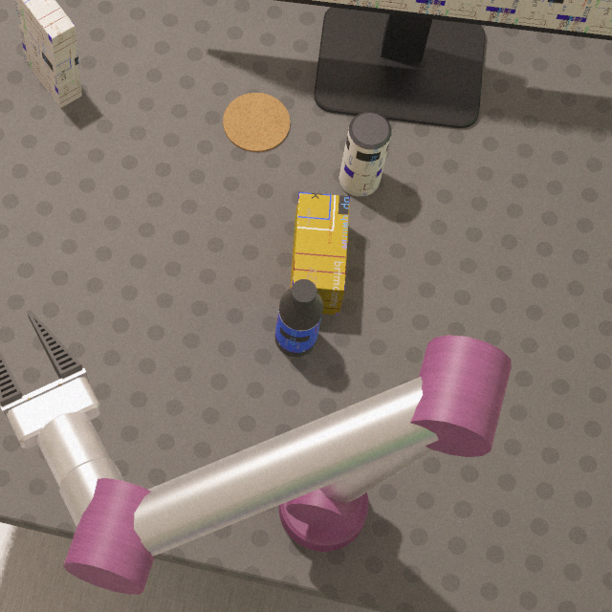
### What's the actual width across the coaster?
About 0.09 meters.

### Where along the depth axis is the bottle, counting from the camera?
About 1.89 meters.

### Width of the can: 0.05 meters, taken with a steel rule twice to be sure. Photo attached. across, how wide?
0.05 meters.

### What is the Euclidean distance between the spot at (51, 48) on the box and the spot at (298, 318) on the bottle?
About 0.46 meters.

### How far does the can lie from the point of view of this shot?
About 1.93 meters.

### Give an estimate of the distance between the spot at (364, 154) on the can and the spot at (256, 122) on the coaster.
About 0.2 meters.

